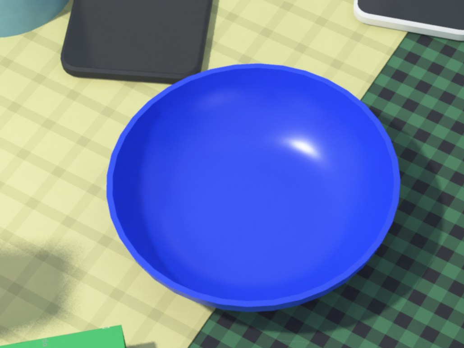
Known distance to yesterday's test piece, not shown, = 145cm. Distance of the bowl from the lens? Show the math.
Actual size ≈ 14.2 cm
Edge pixels: (107, 175), (398, 199)
Size in pixels = √((398 − 107)² + (199 − 175)²) = 292 px
Focal length ≈ 1360 px
Depth = focal length × actual size ÷ size in pixels = 1360 × 14.2 ÷ 292 = 66.1 cm
